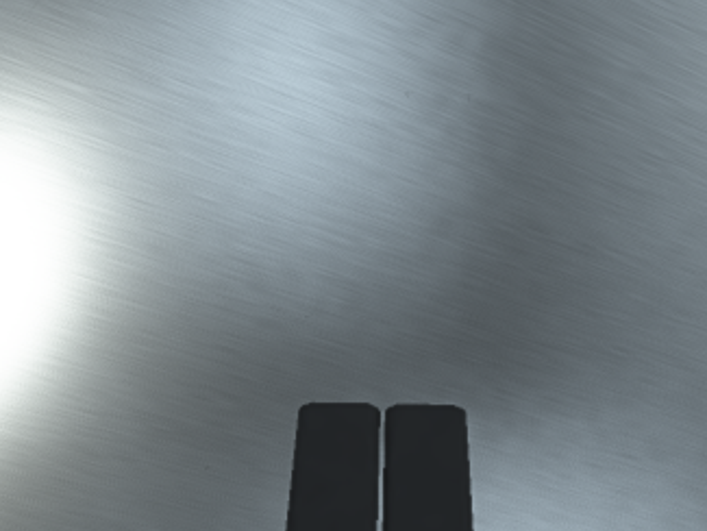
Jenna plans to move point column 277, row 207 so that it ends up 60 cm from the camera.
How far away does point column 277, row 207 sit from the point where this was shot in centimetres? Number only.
48.2
